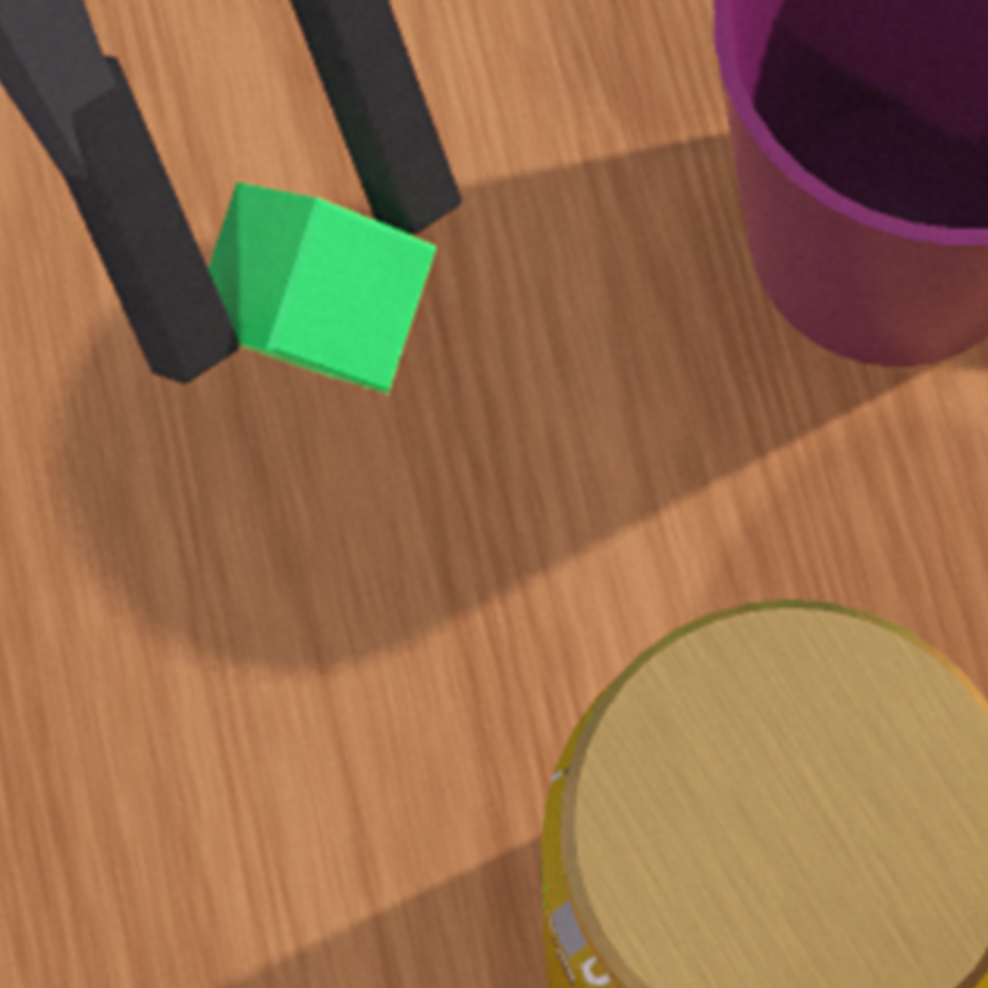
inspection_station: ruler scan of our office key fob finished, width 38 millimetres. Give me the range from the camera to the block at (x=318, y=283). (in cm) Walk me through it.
Real size ≈ 2.6 cm
Endpoints: (213, 250), (412, 316)
Apparent size = √((412 − 213)² + (316 − 250)²) = 210 px
Focal length ≈ 2520 px
Distance from the camera = focal length × real size ÷ apparent size = 2520 × 2.6 ÷ 210 = 31.2 cm
